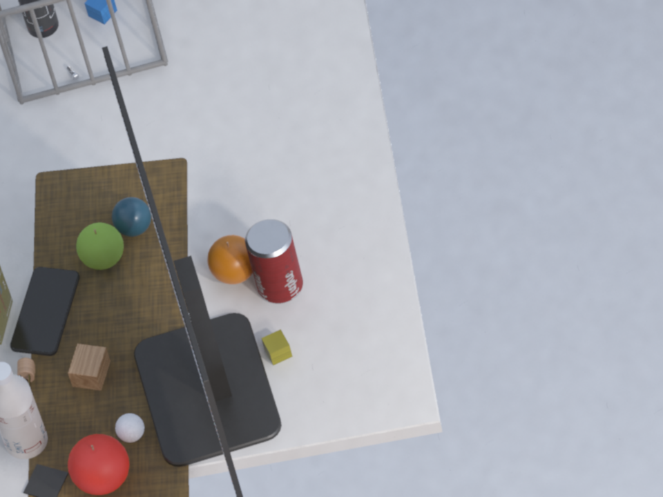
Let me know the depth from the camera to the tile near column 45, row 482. approx. 5.2 m
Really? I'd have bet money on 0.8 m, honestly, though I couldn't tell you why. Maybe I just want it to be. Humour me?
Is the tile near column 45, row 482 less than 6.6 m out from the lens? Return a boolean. true
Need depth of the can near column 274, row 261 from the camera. approx. 5.2 m
